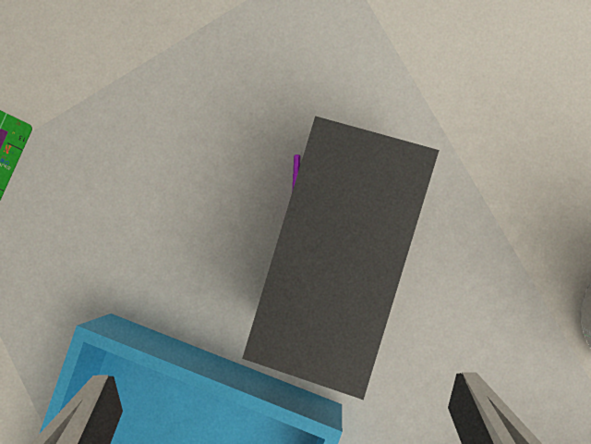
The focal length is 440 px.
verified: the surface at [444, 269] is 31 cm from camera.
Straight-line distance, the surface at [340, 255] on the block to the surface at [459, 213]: 13 cm.
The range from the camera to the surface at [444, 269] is 31 cm.
